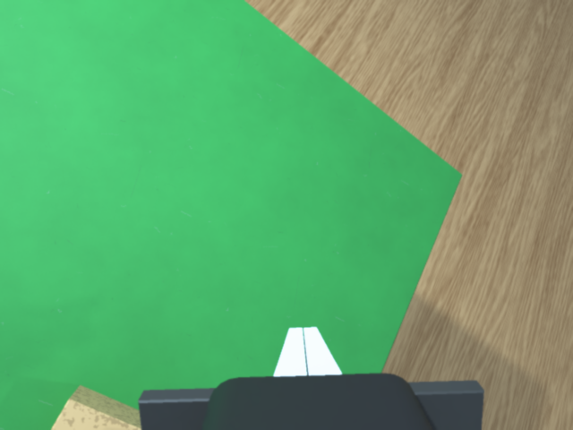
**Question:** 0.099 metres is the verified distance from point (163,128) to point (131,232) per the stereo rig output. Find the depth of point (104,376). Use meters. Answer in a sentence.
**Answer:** The depth is 0.308 metres.

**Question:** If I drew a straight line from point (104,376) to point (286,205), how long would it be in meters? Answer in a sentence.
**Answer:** It comes to 0.207 metres.

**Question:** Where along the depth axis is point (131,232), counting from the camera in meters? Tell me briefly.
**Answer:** 0.341 metres.

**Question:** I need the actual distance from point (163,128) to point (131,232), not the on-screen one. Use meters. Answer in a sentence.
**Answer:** The stated value is 0.099 metres.

